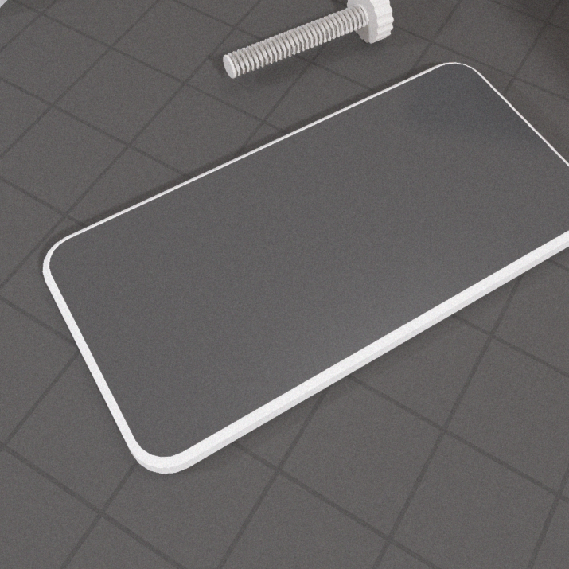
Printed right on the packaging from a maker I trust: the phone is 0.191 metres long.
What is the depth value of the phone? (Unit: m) 0.277 metres.
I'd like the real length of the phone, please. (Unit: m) 0.191 metres.
